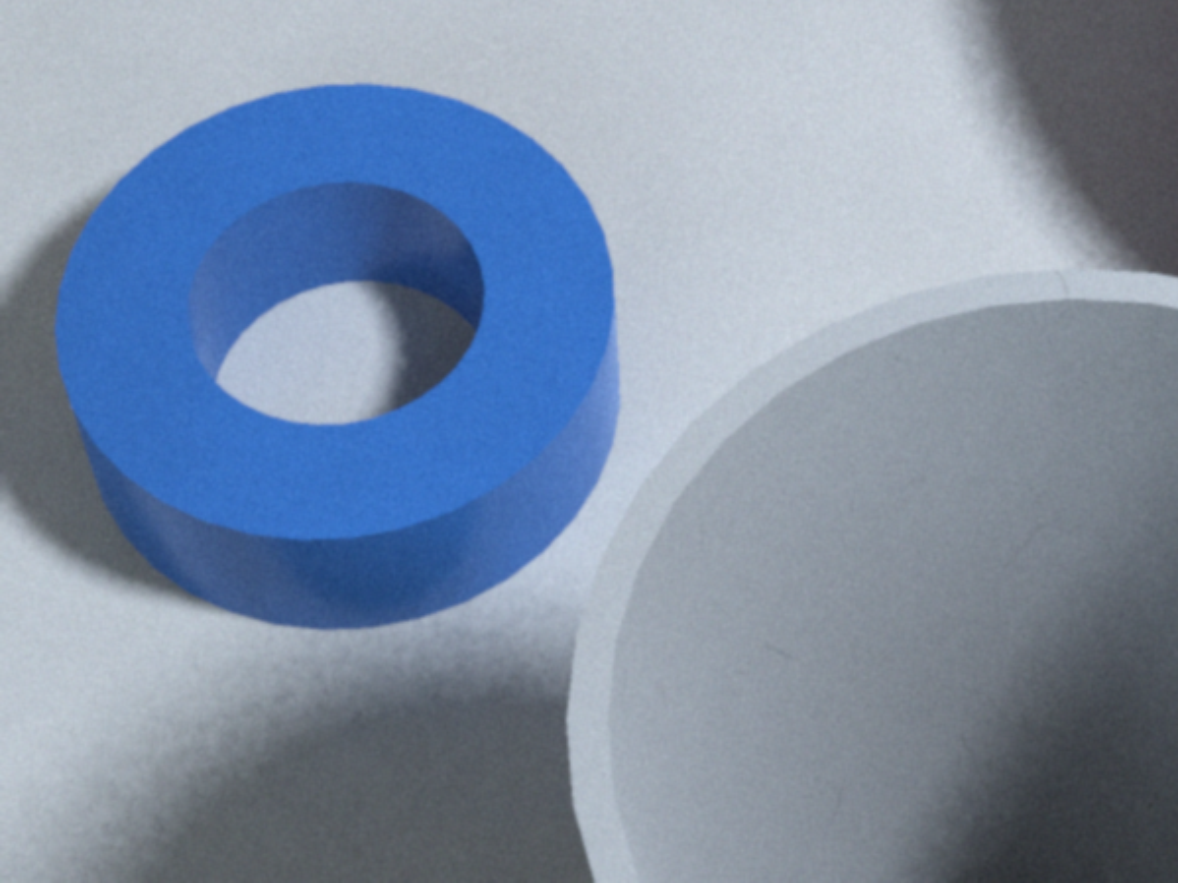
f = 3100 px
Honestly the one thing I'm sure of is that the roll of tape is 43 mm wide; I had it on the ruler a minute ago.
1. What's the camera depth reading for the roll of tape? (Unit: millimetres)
Approx. 254 mm.
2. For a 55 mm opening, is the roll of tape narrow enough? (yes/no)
Yes.
